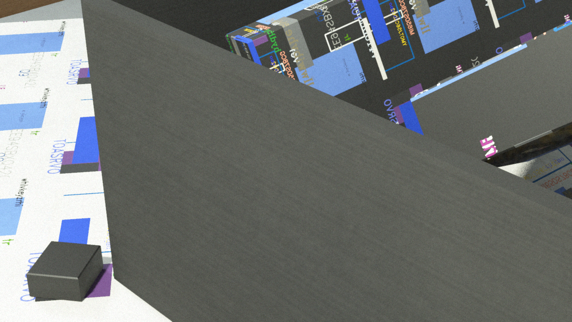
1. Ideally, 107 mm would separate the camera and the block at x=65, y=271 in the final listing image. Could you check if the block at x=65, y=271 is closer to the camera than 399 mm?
No
